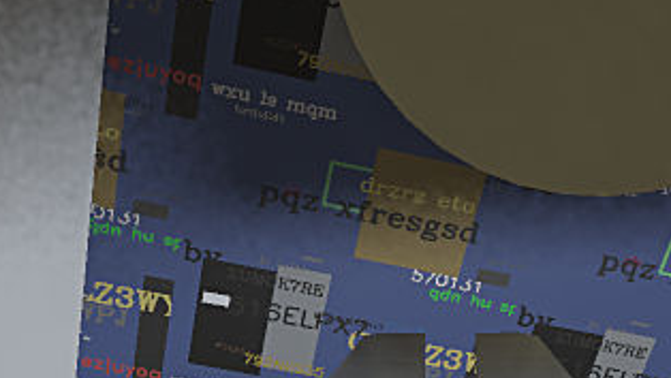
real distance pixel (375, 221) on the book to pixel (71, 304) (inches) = 3.5
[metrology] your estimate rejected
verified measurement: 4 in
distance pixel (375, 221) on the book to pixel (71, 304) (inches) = 4
